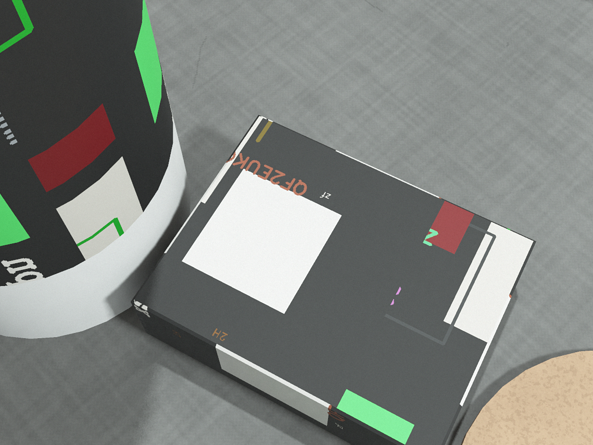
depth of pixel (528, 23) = 29 cm
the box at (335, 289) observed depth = 21 cm
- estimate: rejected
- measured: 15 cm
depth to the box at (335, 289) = 15 cm
